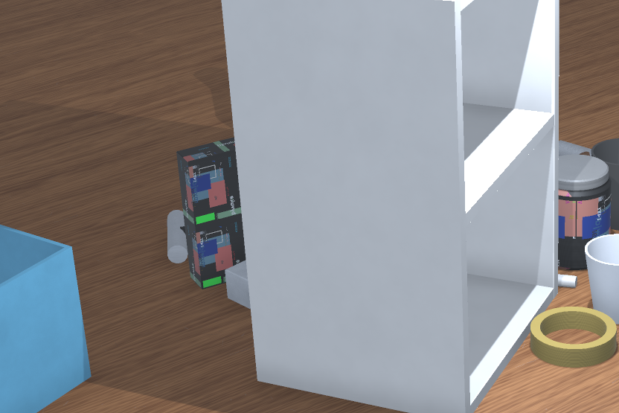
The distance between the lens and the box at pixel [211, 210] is 2 meters.
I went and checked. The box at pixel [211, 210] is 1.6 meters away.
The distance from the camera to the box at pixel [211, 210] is 1.6 meters.
